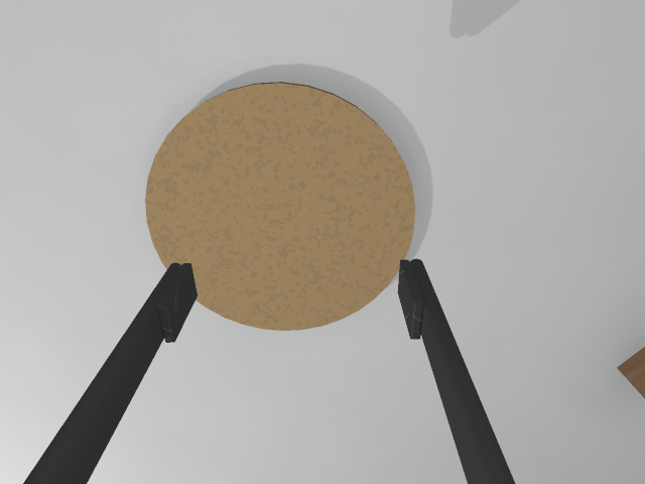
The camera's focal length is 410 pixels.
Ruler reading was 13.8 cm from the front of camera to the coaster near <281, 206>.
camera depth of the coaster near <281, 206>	13.8 cm
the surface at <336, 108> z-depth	12.4 cm
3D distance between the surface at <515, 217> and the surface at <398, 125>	5.5 cm
